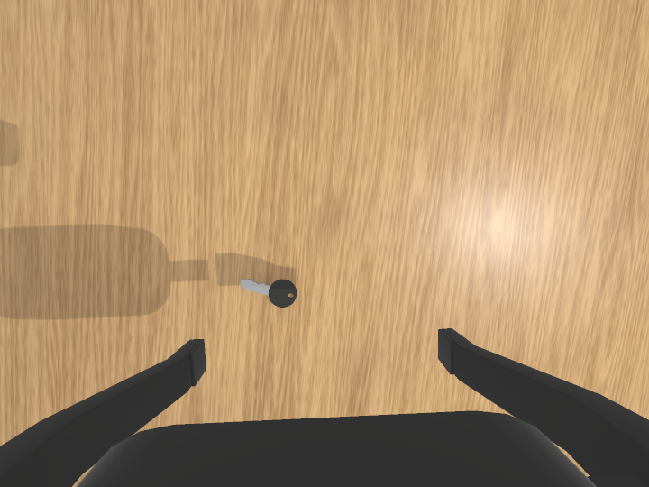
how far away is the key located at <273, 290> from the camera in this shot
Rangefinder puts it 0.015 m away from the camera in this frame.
Roughly 0.272 m. The 0.015 m figure must have the wrong number or unit.
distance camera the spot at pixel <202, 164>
0.262 m
